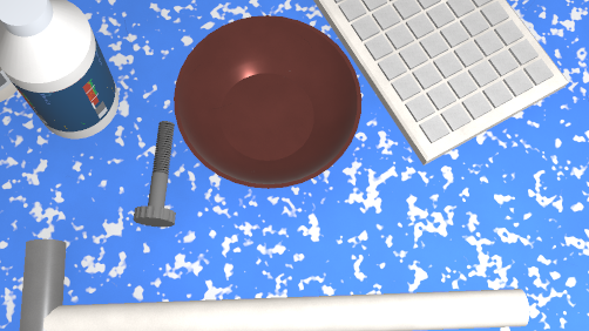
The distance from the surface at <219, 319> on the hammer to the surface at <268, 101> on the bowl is 0.168 m.
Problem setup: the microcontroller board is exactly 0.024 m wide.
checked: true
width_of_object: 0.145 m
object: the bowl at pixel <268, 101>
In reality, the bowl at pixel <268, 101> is 0.145 m wide.
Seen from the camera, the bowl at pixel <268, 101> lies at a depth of 0.586 m.
